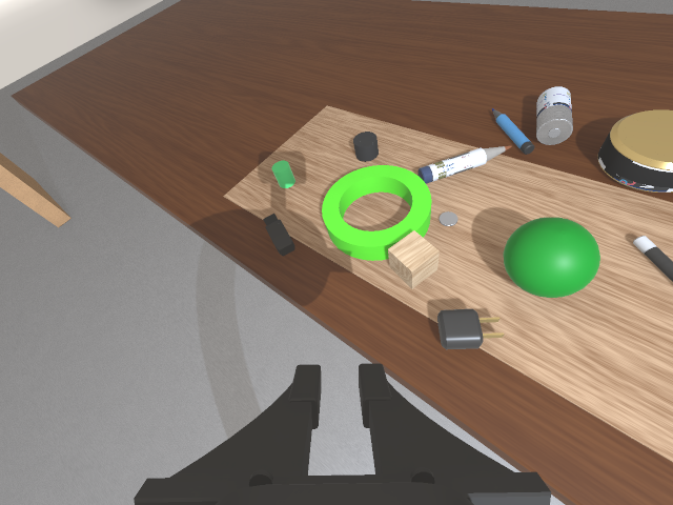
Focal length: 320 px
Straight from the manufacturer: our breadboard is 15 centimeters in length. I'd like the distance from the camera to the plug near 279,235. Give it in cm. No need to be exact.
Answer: 35 centimeters from the camera.
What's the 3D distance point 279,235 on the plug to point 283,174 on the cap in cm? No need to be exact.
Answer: About 9 centimeters.
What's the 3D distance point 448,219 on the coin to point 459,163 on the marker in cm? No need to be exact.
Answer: Estimated: 7 centimeters.
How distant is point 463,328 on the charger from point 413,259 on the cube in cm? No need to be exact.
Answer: That's roughly 7 centimeters.
